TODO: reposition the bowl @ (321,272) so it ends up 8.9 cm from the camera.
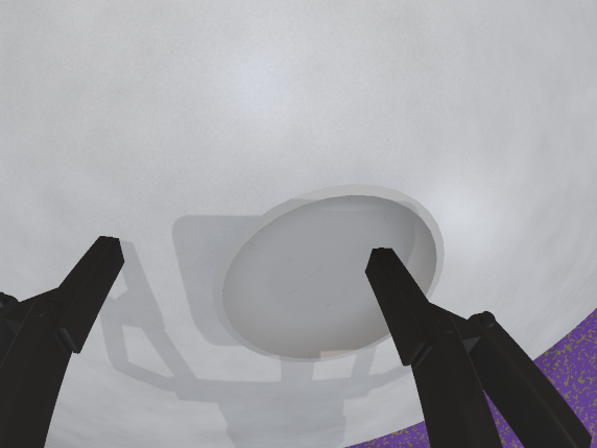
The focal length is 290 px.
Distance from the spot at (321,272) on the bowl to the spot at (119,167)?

7.3 cm

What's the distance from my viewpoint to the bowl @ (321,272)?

9.9 cm

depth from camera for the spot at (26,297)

9.3 cm

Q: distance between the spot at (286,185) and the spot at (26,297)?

13.2 cm

